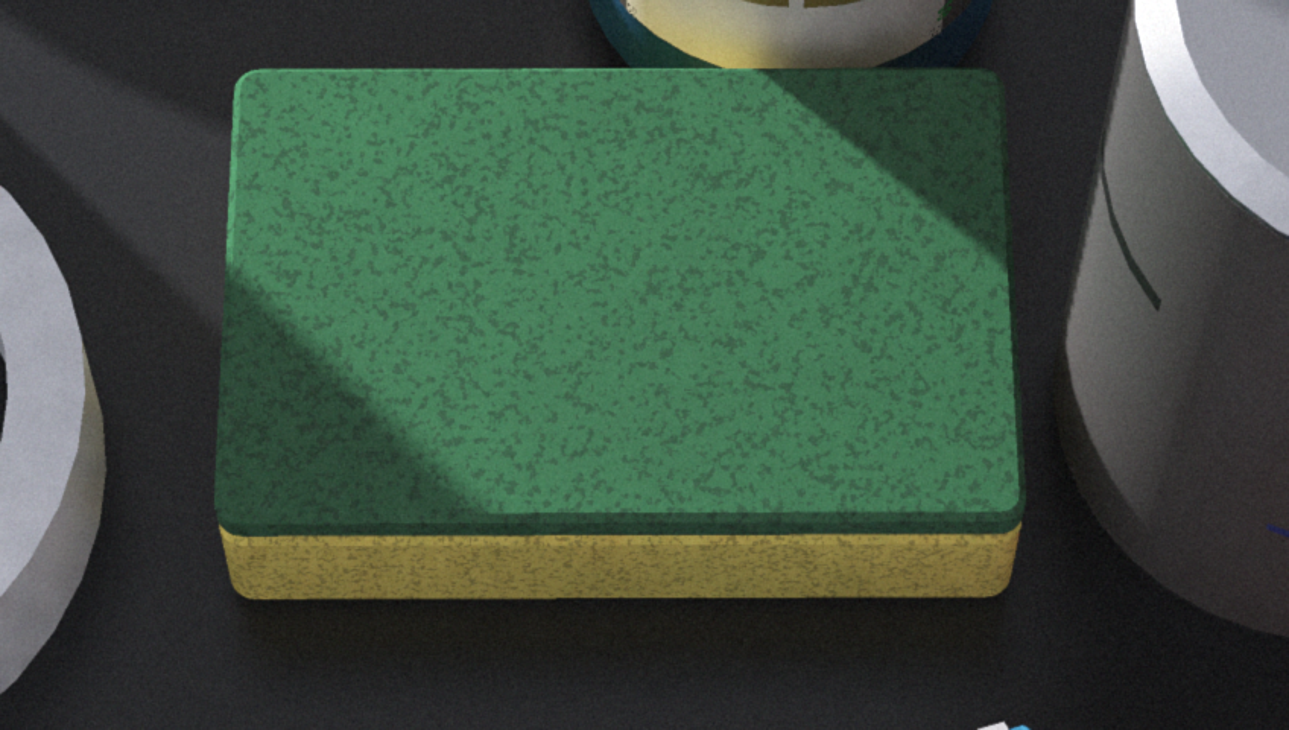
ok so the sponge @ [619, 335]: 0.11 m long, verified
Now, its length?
The answer is 0.11 m.
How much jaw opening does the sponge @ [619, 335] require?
0.08 m
